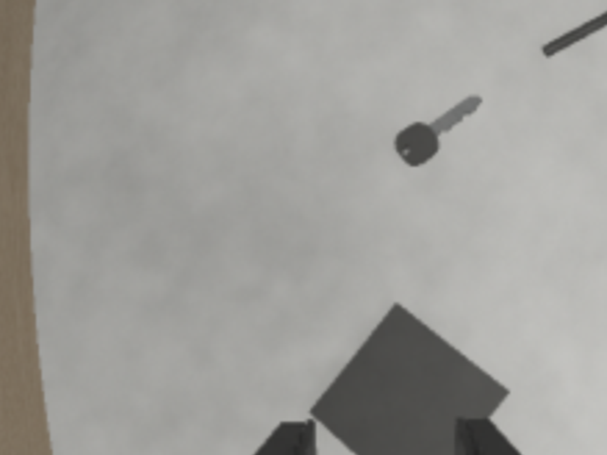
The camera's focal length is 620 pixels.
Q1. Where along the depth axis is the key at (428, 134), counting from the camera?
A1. about 270 mm

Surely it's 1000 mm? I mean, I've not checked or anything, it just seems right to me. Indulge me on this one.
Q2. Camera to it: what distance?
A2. about 270 mm

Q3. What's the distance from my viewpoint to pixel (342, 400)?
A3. about 252 mm

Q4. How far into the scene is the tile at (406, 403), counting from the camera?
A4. about 241 mm

